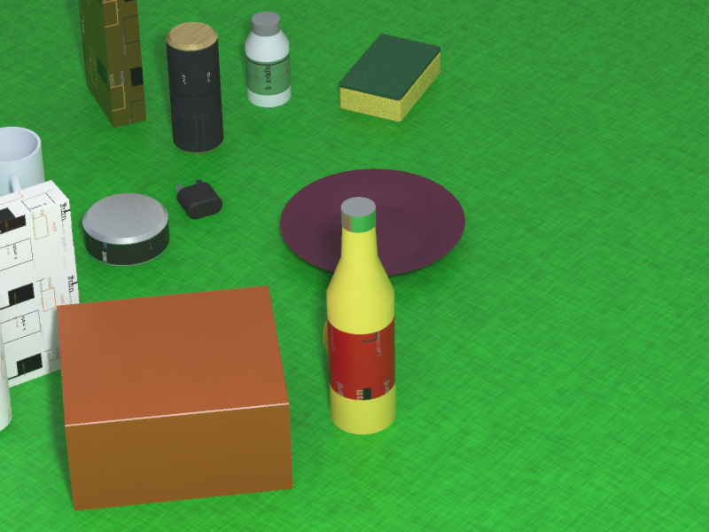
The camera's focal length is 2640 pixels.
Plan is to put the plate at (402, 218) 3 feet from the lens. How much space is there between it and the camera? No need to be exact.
approx. 9 feet
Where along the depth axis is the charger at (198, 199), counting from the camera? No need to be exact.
approx. 9 feet
